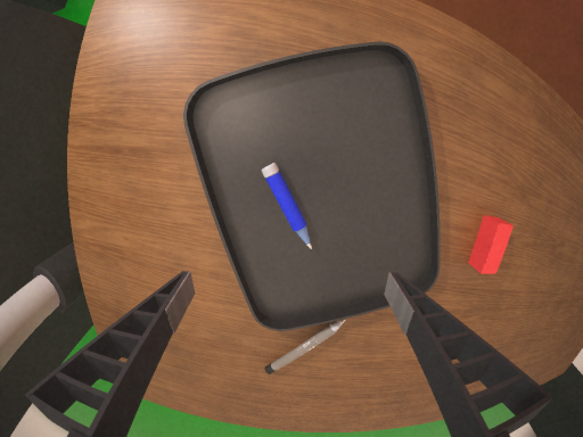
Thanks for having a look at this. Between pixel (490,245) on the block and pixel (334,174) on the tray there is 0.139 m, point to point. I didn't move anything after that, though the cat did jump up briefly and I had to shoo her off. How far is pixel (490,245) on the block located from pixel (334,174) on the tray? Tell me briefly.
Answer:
0.139 m, going by the figure you gave.
